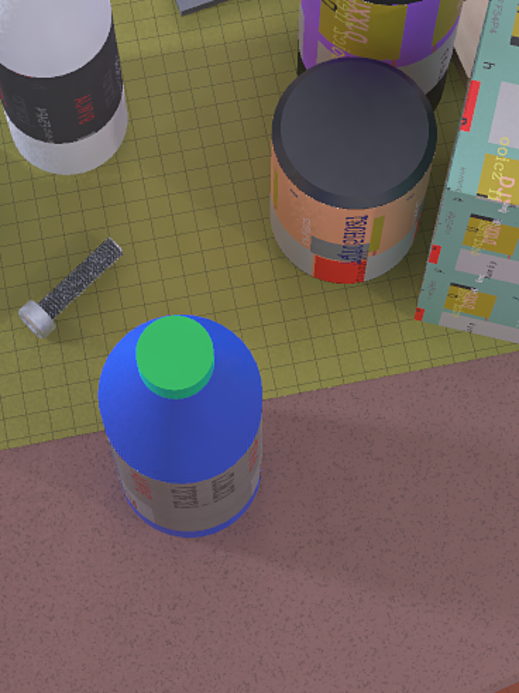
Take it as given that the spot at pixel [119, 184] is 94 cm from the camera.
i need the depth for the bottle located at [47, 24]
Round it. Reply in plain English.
It's 80 cm away.

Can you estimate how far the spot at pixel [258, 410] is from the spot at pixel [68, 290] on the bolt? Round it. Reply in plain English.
It comes to 17 cm.

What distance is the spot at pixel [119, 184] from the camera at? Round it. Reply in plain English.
The depth is 94 cm.

